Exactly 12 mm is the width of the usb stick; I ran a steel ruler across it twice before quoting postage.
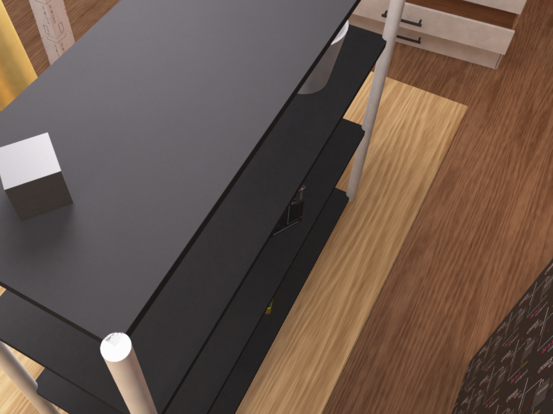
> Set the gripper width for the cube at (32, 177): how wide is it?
Close to 34 mm.
